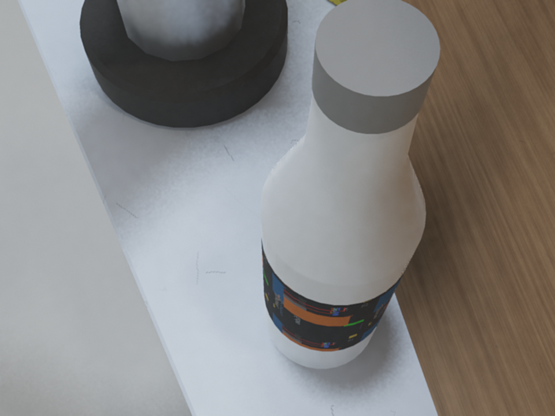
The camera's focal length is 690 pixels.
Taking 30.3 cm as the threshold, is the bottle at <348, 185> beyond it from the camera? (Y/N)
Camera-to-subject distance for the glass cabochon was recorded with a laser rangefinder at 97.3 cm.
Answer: N
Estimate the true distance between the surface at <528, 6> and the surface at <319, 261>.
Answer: The distance is about 10.2 cm.
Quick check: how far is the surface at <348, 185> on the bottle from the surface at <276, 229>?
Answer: 4.5 cm
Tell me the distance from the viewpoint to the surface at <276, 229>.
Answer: Close to 23.9 cm.
